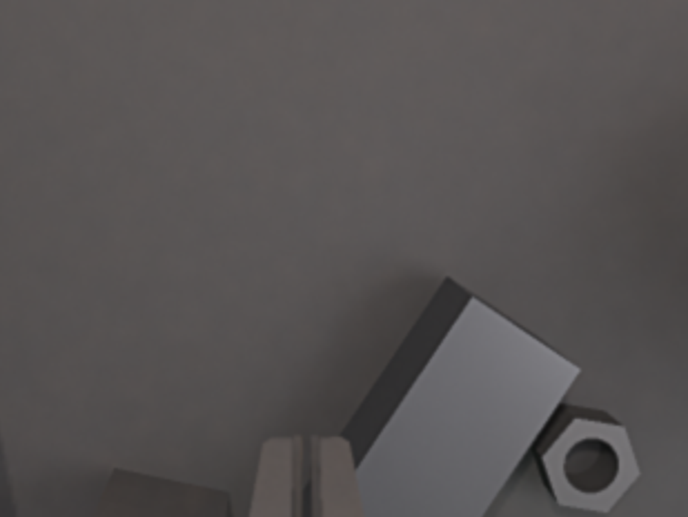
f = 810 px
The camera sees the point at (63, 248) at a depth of 23.7 cm.
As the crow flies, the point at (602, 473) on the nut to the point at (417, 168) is 10.7 cm.
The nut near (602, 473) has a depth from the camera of 25.6 cm.
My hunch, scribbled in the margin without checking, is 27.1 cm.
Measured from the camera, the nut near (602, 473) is 25.6 cm away.
